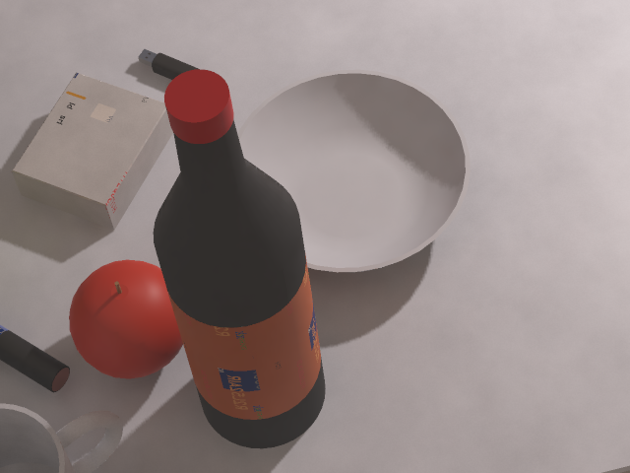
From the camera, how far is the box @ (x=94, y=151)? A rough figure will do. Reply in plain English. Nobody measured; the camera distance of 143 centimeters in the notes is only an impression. I'd estimate 109 centimeters.
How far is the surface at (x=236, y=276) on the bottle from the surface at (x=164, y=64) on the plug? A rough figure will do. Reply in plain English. Around 34 centimeters.
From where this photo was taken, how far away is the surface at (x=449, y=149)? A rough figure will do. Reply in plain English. The surface at (x=449, y=149) sits about 108 centimeters away.
